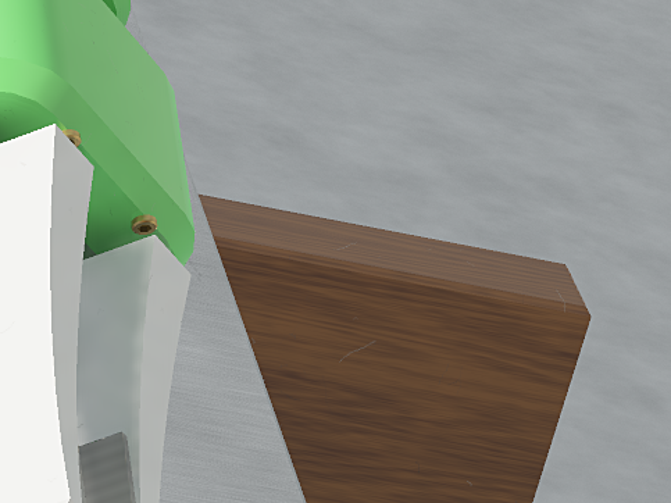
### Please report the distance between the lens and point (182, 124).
Roughly 3978 mm.

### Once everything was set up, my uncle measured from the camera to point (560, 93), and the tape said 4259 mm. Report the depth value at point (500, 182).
4045 mm.

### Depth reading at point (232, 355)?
1368 mm from the camera.

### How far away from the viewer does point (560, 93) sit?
The depth is 4259 mm.

